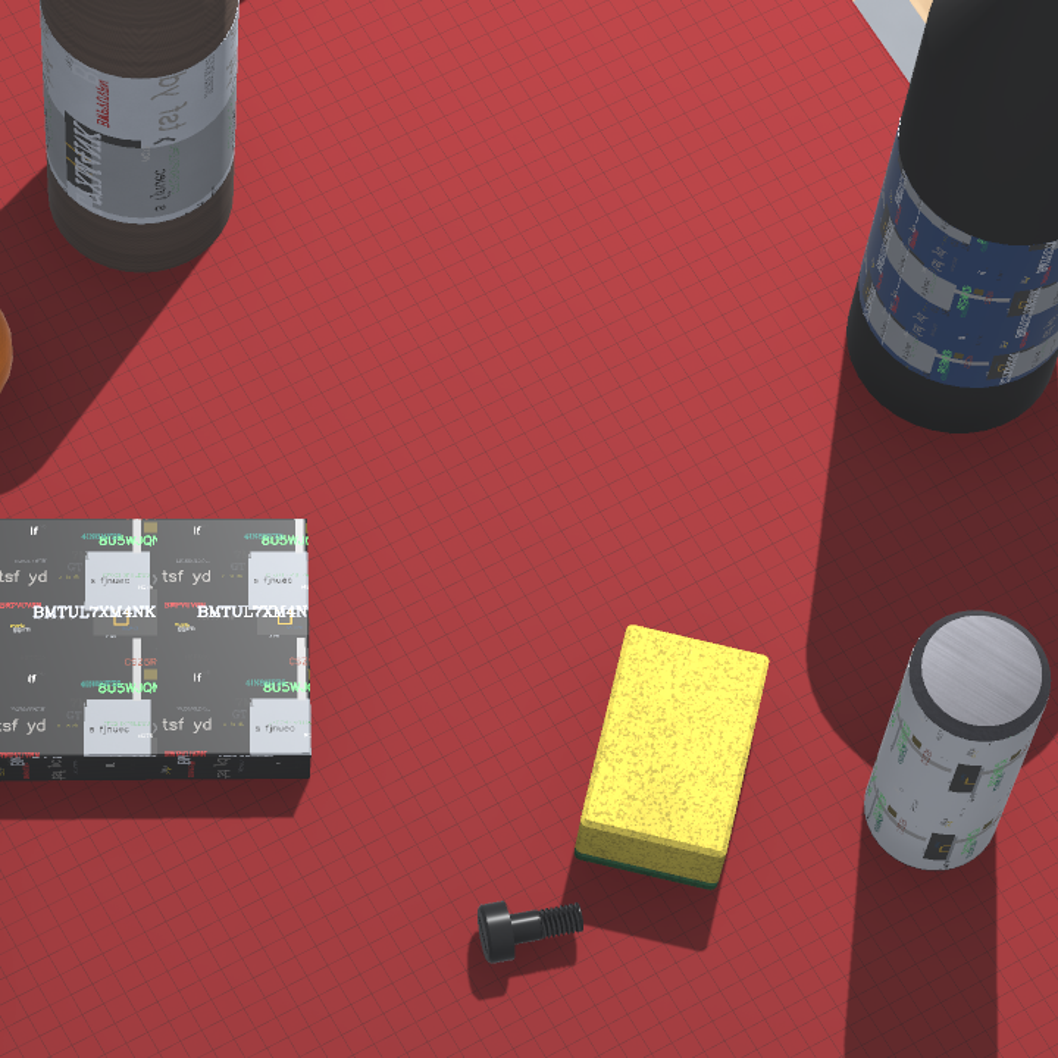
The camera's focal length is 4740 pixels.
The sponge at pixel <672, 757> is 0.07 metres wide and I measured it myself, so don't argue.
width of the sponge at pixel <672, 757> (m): 0.07
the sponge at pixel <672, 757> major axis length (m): 0.12
